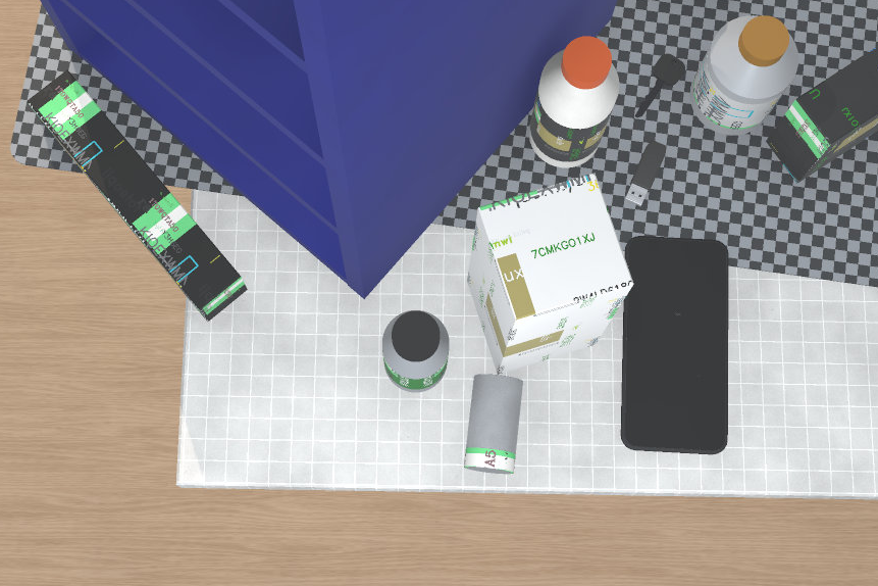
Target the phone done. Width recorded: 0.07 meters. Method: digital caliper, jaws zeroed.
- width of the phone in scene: 0.07 meters.
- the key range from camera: 1.15 meters.
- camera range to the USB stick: 1.13 meters.
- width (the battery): 0.03 meters.
